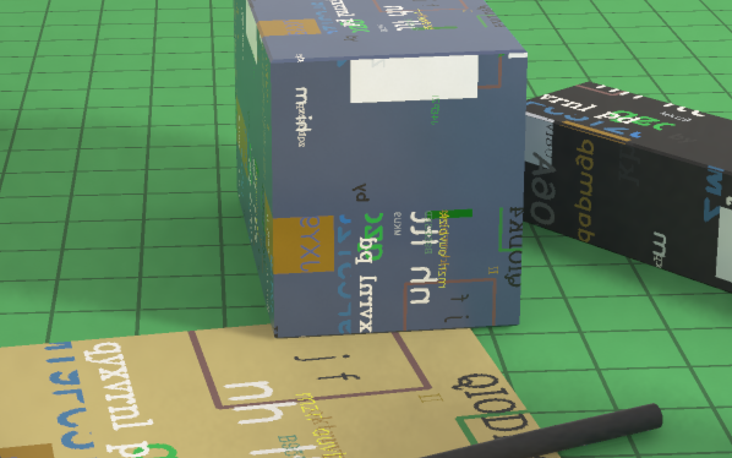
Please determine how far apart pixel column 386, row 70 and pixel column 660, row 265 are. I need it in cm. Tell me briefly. It's about 12.6 centimeters.
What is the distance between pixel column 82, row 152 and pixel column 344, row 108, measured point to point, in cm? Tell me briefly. It's about 20.4 centimeters.
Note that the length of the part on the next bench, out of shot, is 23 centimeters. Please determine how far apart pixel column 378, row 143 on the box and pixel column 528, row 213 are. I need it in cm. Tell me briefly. That's roughly 11.8 centimeters.
